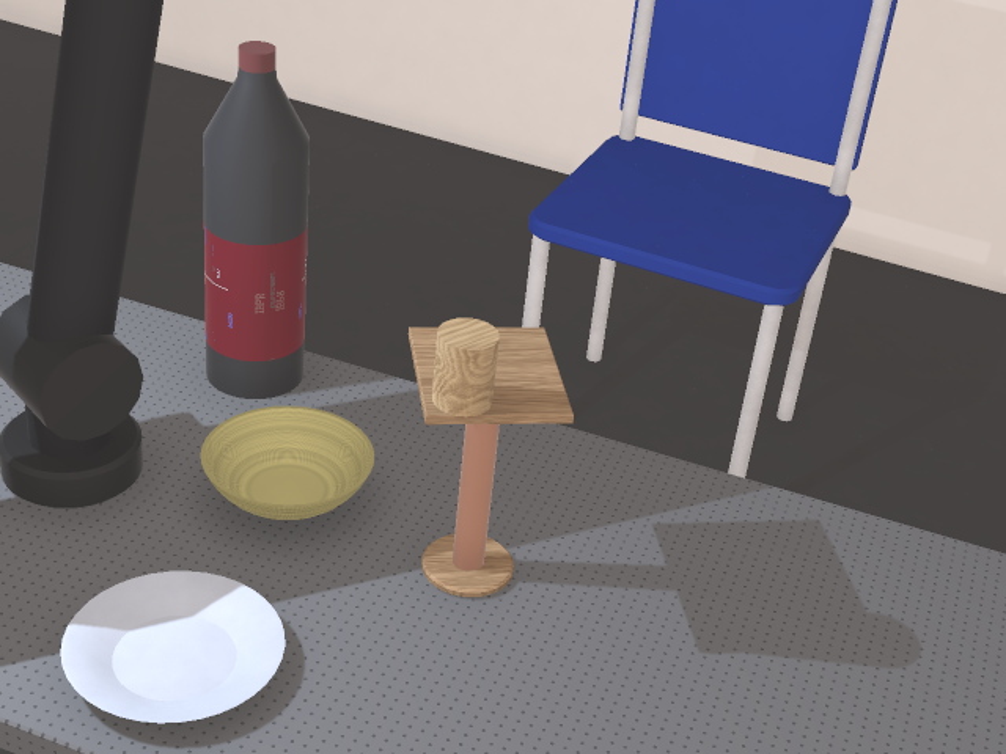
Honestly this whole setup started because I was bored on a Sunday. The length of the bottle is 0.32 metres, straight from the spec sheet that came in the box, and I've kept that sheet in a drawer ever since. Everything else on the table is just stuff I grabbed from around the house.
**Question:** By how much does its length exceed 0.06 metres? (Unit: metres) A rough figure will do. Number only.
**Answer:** 0.26

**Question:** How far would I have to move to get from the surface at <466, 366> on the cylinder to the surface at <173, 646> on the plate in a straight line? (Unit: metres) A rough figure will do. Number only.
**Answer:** 0.3

